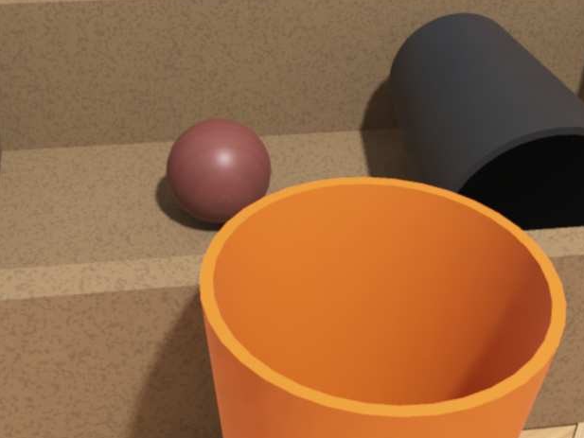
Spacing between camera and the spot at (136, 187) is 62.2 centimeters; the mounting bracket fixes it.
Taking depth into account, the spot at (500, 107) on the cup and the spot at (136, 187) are 22.6 centimeters apart.
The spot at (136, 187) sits 62.2 centimeters from the camera.
